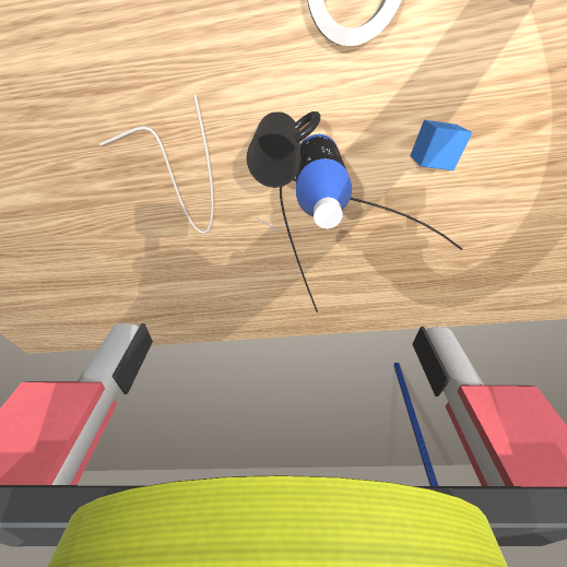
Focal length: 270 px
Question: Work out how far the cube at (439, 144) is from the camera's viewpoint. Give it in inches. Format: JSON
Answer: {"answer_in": 14.6}

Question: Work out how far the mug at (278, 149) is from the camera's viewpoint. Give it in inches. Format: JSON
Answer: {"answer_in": 16.8}

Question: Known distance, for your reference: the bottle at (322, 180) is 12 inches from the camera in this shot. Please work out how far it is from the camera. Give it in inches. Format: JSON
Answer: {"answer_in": 12}

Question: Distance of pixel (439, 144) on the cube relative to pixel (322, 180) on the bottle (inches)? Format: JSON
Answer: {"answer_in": 7.8}

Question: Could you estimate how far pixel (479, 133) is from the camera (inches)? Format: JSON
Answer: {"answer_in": 16}

